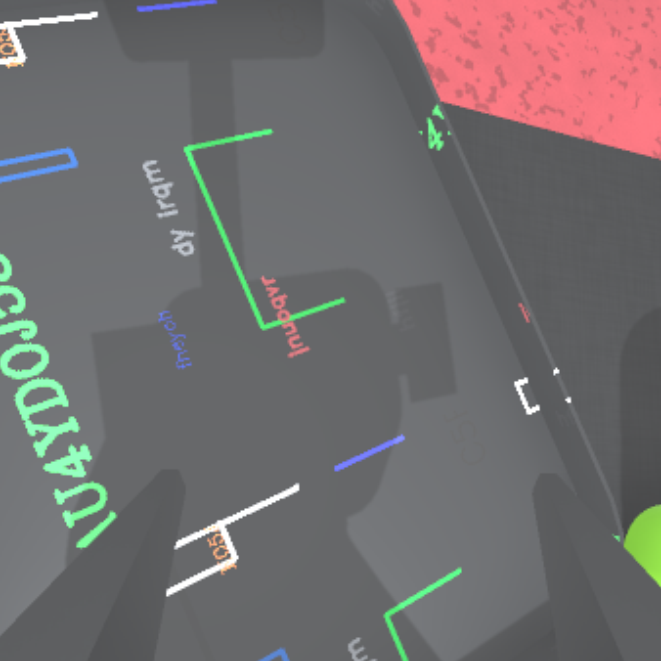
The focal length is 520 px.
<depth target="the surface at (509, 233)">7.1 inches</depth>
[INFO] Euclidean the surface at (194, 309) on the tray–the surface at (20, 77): 2.9 inches
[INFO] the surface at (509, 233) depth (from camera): 7.1 inches
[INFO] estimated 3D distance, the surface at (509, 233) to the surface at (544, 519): 4.7 inches
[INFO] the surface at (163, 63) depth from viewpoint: 6.4 inches
